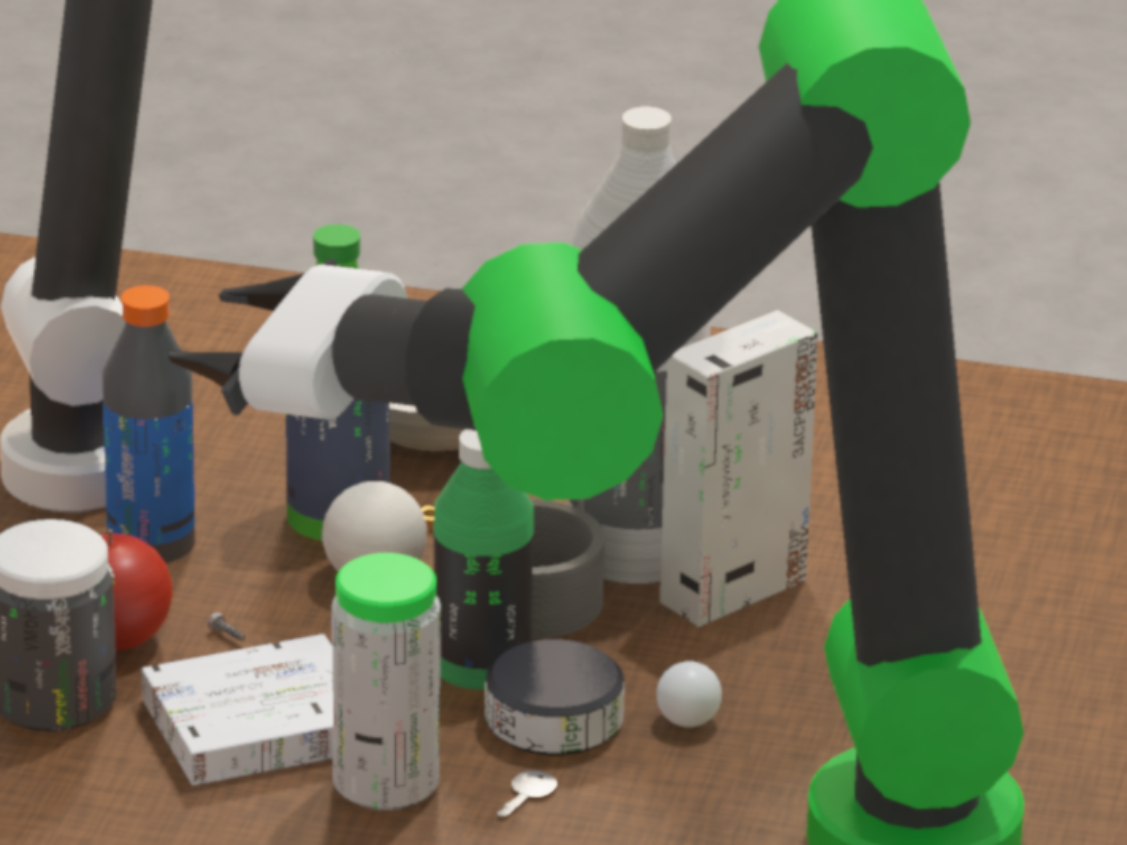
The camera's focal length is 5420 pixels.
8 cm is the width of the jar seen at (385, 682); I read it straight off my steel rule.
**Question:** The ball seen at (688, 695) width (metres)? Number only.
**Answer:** 0.05

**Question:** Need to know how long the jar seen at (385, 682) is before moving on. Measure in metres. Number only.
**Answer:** 0.2

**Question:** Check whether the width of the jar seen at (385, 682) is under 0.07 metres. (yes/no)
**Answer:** No

